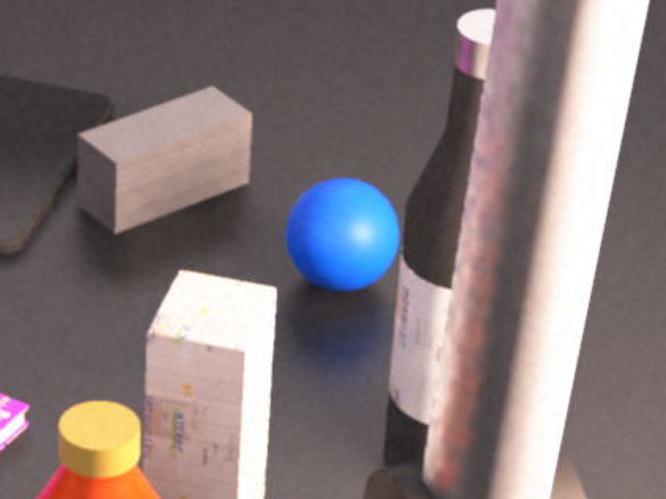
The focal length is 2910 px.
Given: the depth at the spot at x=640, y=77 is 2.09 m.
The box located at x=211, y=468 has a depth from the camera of 1.42 m.
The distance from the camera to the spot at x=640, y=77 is 2.09 m.
